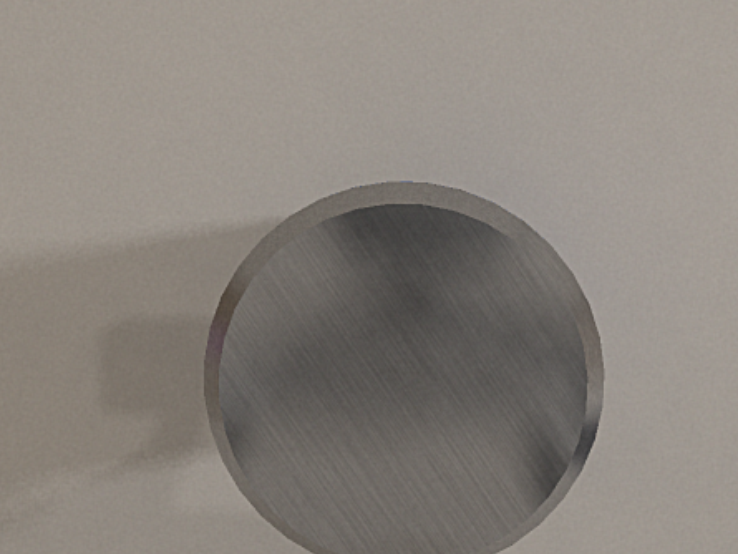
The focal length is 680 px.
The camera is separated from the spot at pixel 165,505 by 24.3 centimeters.
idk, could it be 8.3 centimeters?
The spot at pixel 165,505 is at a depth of 24.3 centimeters.
